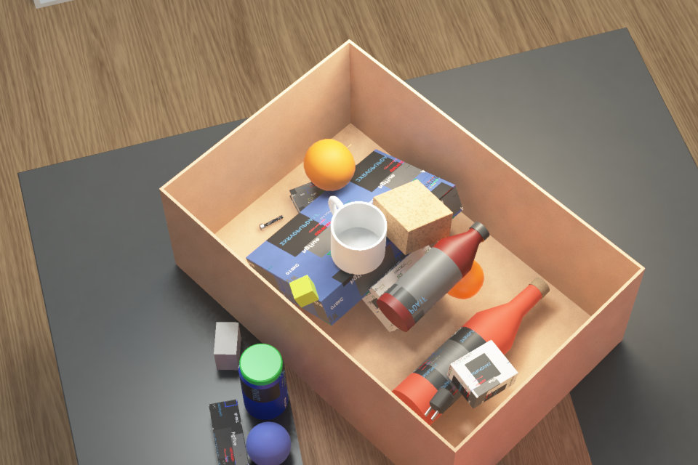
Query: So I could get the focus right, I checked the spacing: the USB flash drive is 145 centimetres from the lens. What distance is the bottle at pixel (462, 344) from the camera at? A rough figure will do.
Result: approximately 219 centimetres
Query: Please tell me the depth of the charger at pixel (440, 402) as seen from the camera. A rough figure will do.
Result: approximately 213 centimetres
